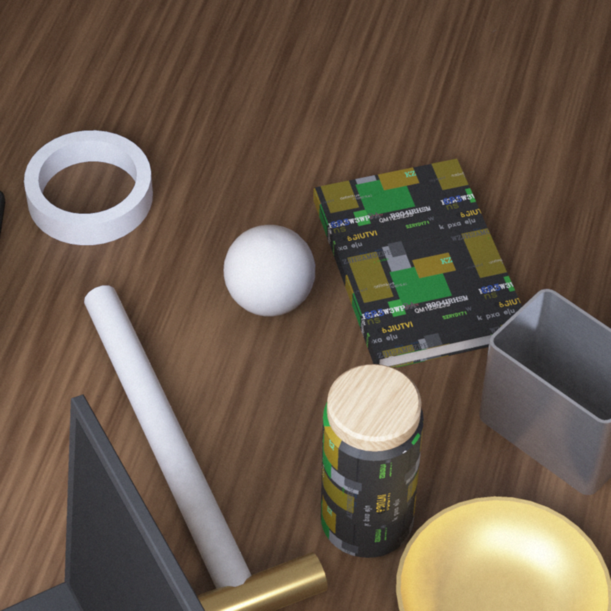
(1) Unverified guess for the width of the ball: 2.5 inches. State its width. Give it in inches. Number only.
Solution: 2.6
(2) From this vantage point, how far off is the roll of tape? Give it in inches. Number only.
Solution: 54.4
